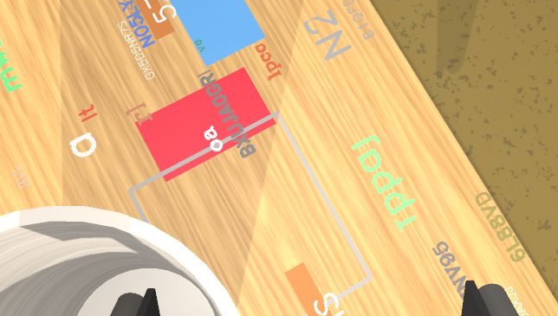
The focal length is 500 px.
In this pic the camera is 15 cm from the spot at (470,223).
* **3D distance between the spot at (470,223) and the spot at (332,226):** 4.2 cm
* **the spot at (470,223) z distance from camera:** 15 cm
